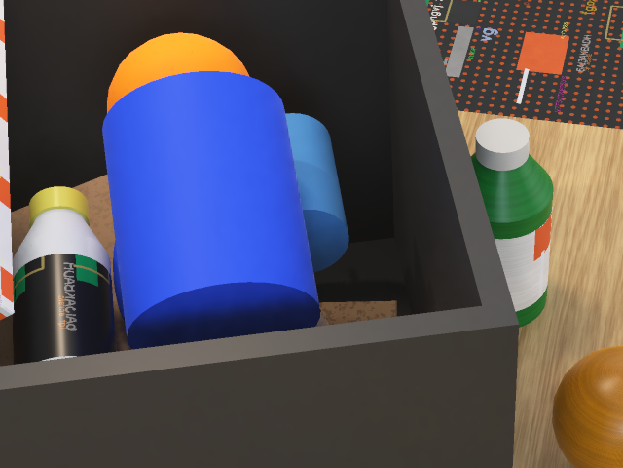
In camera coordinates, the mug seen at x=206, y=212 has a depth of 28 in.
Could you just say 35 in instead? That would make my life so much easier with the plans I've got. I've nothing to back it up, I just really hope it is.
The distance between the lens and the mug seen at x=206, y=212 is 28 in.
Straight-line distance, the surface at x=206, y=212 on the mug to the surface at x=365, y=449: 5 in.
